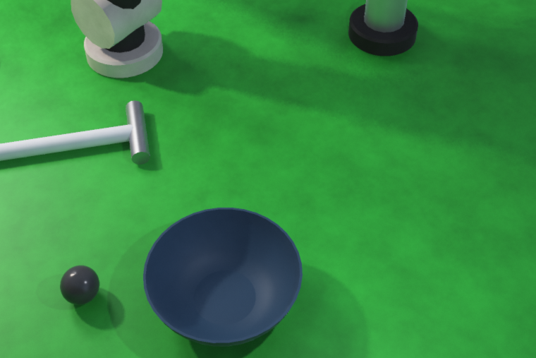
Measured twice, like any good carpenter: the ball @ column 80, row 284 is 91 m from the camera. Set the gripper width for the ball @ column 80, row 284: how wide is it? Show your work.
91 m can't be right, so I'll go by the picture.
Depth ≈ 91.3 cm
Edges: (60, 284), (99, 284)
Span in the image = 99 − 60 = 39 px
Focal length ≈ 750 px
True span = depth × span in the image ÷ focal length = 91.3 × 39 ÷ 750 = 4.7 cm
